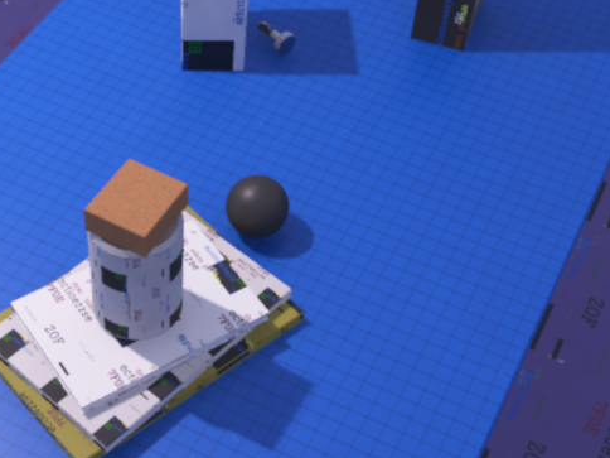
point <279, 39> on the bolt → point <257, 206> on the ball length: 26cm
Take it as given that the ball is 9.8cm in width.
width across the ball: 9.8cm
